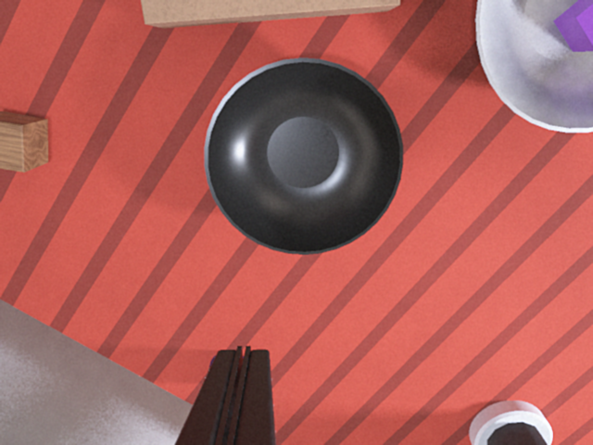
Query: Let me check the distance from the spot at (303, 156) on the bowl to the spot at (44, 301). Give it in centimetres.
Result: 32 cm.
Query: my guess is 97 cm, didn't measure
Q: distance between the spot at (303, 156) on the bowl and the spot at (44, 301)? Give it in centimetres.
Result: 32 cm.
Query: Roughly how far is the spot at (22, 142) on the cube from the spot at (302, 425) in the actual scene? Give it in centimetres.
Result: 42.6 cm.
